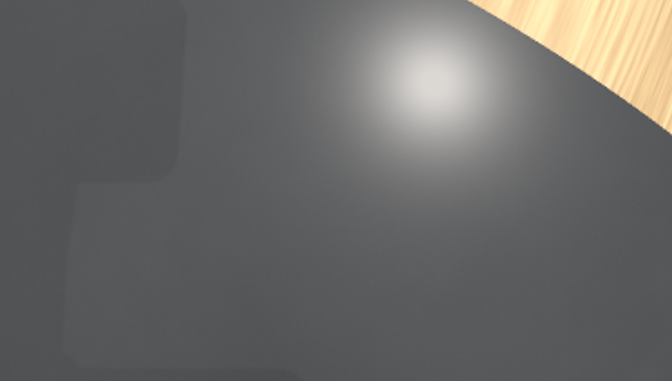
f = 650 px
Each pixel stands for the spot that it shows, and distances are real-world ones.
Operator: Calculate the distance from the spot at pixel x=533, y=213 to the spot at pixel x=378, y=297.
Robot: Approximately 4.1cm
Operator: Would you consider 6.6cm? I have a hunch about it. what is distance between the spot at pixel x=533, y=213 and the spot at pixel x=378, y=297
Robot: Approximately 4.1cm
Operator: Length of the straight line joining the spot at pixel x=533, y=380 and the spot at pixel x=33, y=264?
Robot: Approximately 12.3cm
